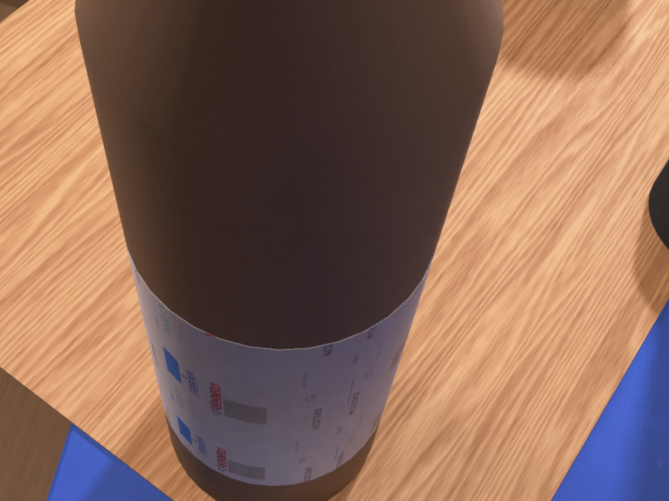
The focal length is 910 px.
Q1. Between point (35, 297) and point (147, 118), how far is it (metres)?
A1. Around 0.262 m

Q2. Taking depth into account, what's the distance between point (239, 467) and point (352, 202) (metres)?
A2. Around 0.166 m

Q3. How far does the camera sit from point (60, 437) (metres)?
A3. Around 1.224 m

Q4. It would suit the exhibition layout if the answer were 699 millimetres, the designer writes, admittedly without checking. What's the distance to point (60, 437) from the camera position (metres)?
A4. Around 1.224 m

